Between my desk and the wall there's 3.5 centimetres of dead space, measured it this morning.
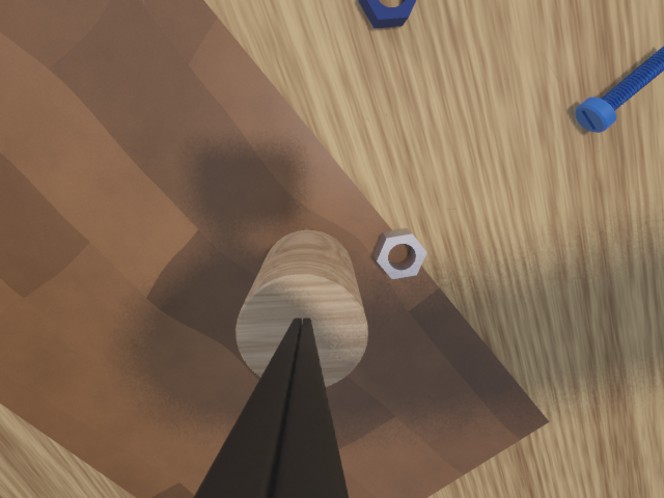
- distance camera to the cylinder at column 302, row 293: 13.7 centimetres
